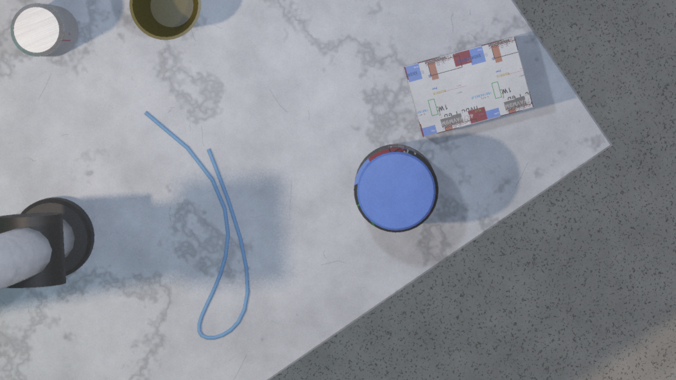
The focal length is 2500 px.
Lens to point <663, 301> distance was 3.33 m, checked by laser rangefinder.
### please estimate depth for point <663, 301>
3.33 m

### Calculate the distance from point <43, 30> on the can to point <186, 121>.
0.2 m

